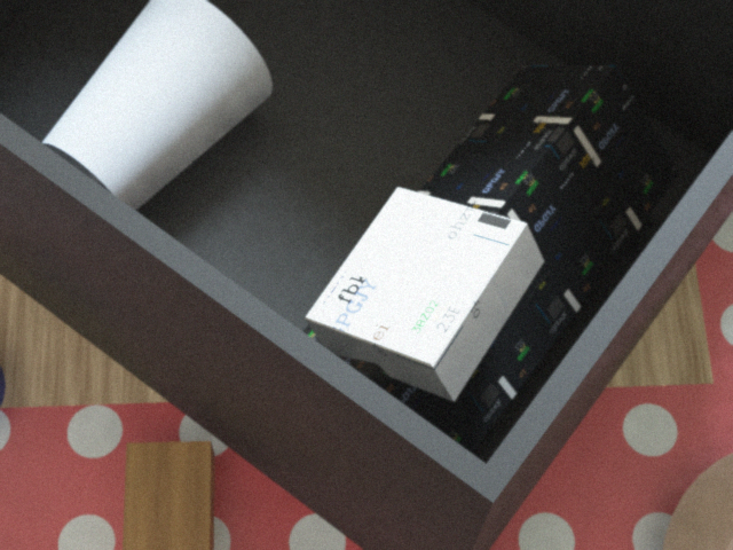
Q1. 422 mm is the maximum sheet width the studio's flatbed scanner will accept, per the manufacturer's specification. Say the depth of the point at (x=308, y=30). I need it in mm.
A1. 771 mm

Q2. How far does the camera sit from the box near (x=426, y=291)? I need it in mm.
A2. 576 mm

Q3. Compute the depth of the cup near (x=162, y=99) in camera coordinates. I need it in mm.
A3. 670 mm

